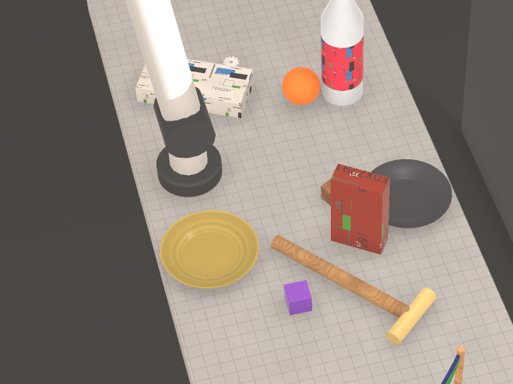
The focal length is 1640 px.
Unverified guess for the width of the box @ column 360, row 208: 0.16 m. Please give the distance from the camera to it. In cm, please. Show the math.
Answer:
Physical size ≈ 9.8 cm
Opposite edges: (331, 208), (388, 210)
Size in pixels = √((388 − 331)² + (210 − 208)²) = 57 px
Distance = focal length × physical size ÷ size in pixels = 1640 × 9.8 ÷ 57 = 282.0 cm
